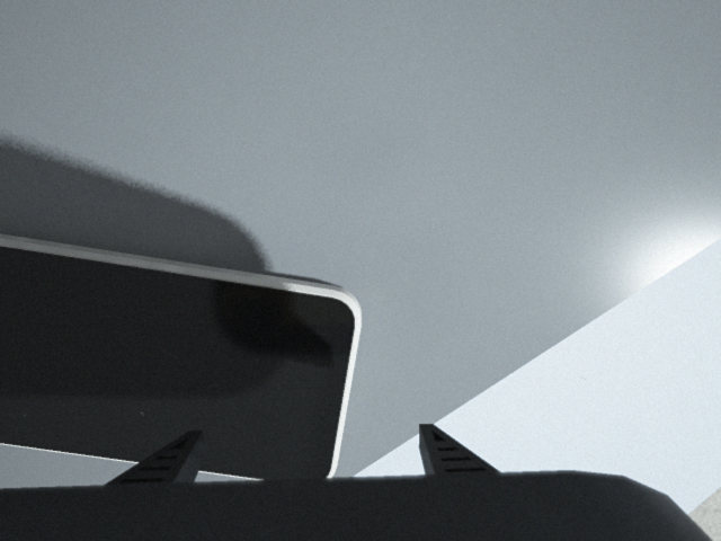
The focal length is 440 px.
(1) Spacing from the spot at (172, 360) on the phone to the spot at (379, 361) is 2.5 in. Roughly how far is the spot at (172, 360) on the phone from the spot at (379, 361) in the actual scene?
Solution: The direct distance between the spot at (172, 360) on the phone and the spot at (379, 361) works out to 2.5 in.
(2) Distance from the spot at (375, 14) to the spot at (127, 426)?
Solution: The spot at (127, 426) and the spot at (375, 14) are 5.6 in apart.
